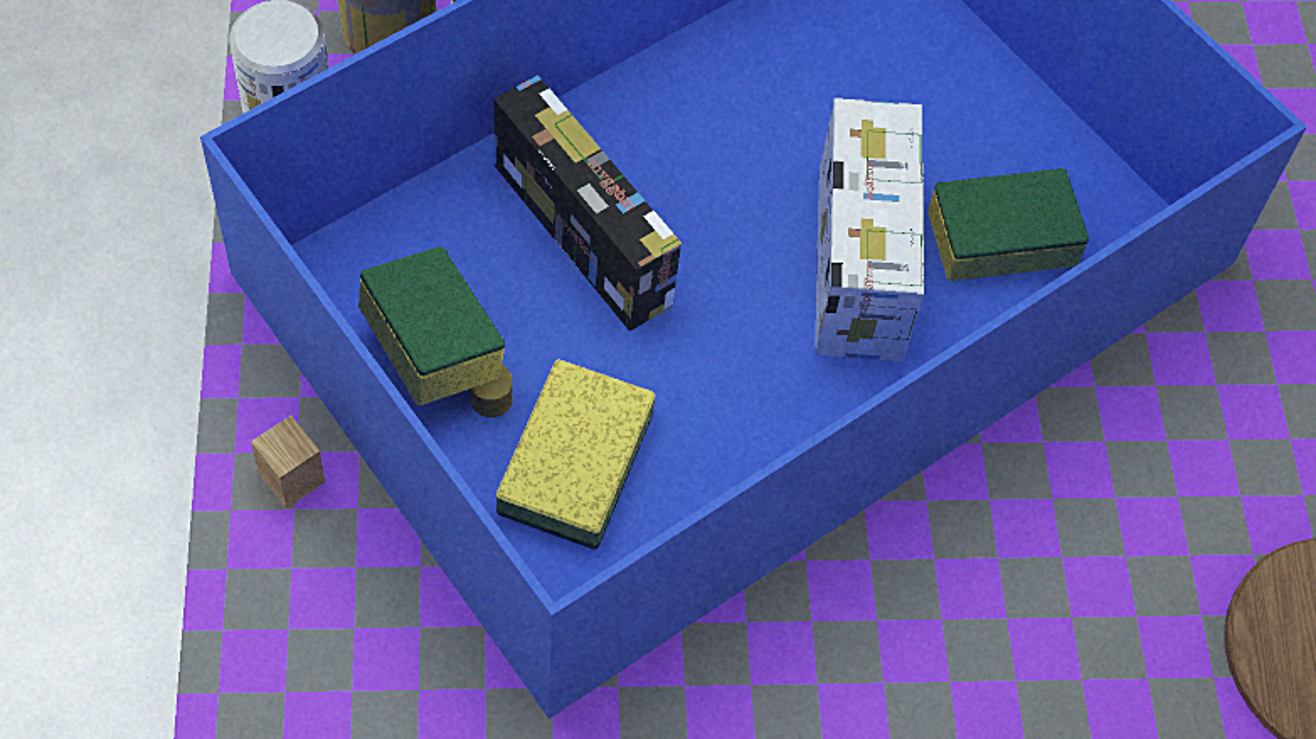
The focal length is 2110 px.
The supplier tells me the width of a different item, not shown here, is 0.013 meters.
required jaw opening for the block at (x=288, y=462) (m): 0.04
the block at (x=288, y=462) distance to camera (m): 1.38
